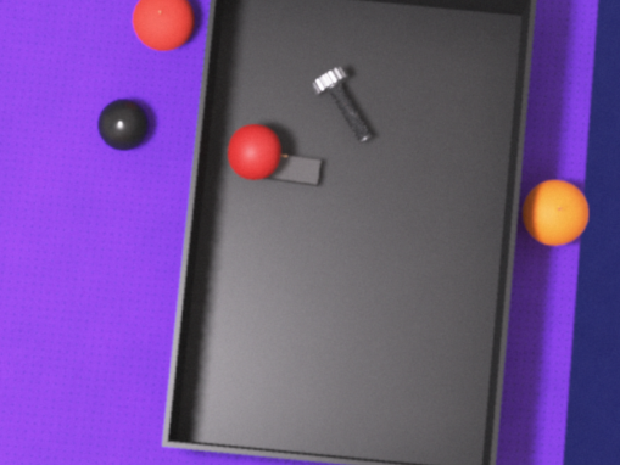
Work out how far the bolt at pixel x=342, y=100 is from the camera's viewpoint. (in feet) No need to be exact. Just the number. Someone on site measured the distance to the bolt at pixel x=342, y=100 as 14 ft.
14
